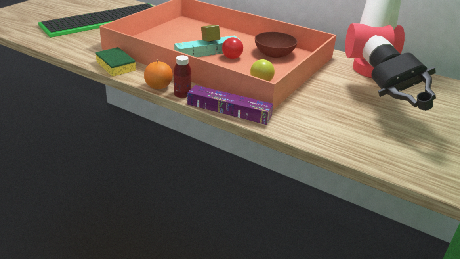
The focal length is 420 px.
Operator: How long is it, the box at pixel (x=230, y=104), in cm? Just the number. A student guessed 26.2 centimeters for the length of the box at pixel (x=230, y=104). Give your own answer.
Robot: 21
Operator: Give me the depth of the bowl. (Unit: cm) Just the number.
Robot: 134.3
